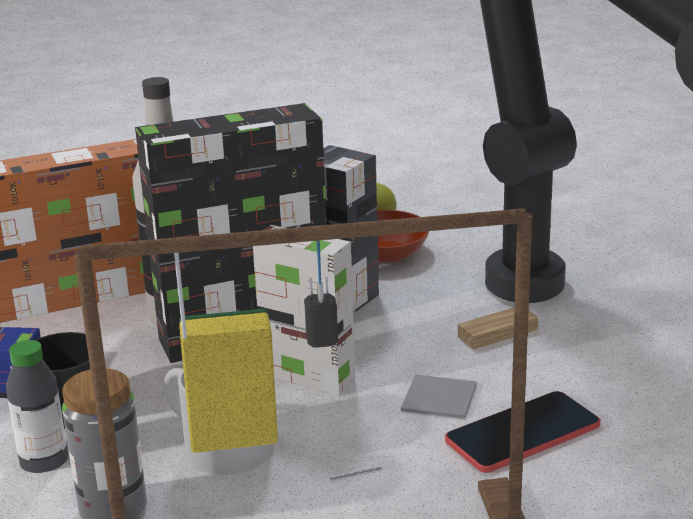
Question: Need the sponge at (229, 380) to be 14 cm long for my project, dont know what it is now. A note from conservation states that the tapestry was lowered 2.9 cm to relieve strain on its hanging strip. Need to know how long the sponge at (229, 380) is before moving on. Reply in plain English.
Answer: I make the sponge at (229, 380) about 11.6 cm.

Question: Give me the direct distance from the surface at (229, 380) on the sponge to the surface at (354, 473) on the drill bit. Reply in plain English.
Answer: About 26.5 cm.

